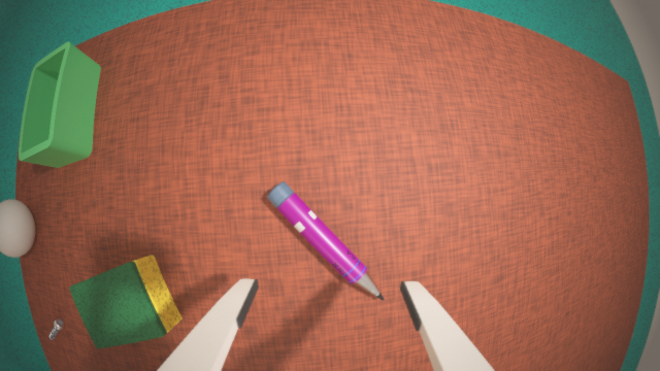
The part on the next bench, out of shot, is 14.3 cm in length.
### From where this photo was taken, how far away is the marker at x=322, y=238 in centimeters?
About 16.8 centimetres.

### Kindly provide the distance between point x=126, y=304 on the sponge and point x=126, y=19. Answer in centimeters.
approx 147.9 centimetres

